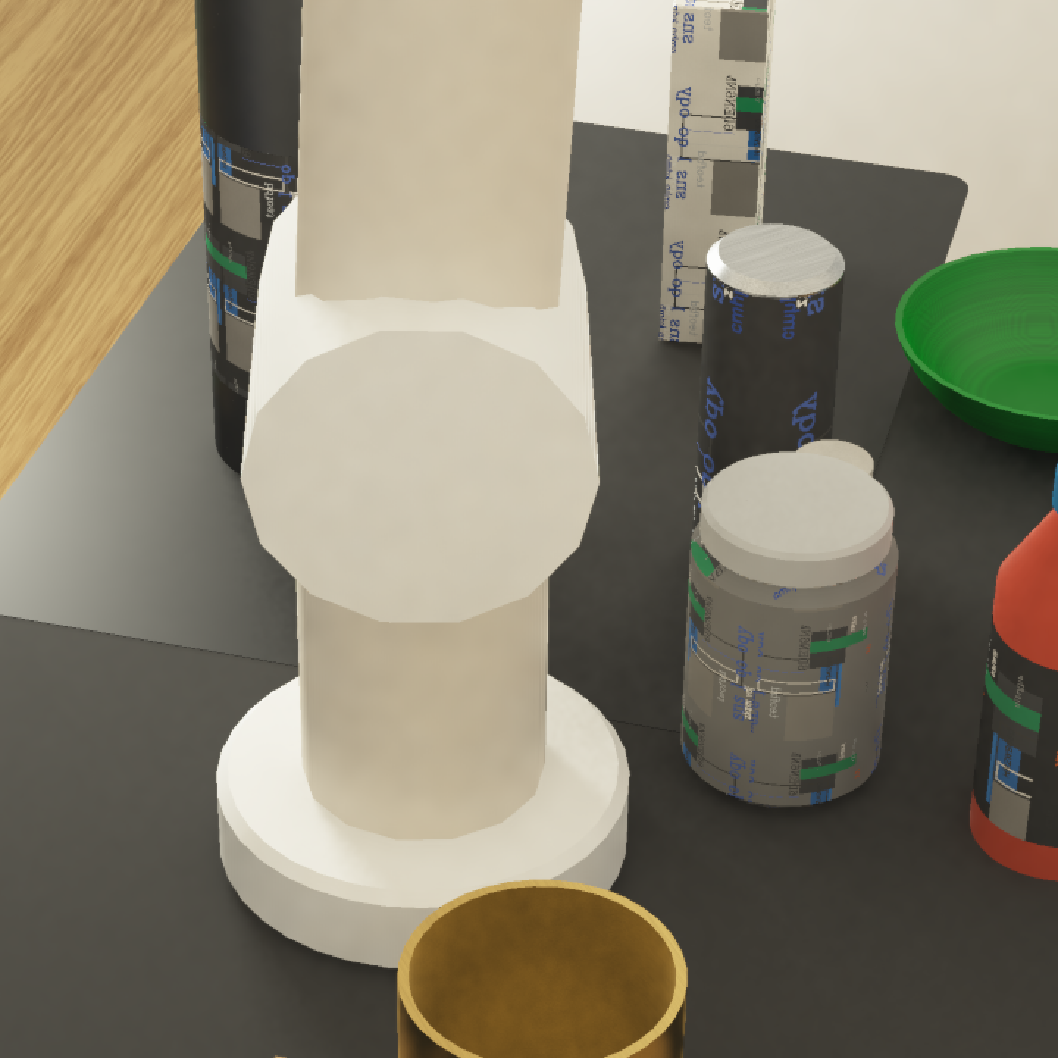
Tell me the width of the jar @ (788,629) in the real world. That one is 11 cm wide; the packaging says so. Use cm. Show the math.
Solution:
Physical size ≈ 11.0 cm (from the question)
No estimate is needed, so the answer is 11.0 cm.
